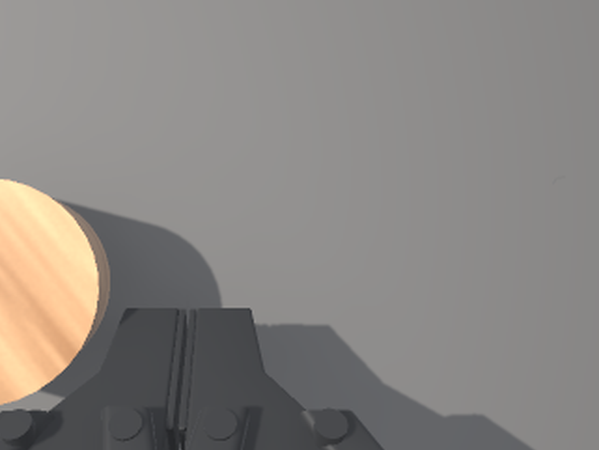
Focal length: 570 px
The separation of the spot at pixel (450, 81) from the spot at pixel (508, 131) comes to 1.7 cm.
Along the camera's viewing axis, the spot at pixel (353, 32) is 12.3 cm out.
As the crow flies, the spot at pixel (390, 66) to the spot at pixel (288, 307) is 5.6 cm.
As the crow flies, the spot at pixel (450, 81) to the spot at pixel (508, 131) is 1.7 cm.
